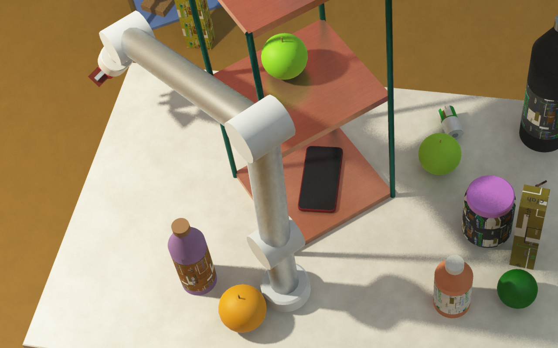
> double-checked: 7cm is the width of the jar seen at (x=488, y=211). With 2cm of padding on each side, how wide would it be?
11cm
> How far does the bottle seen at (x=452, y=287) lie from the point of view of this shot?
134cm
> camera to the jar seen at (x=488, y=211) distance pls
139cm
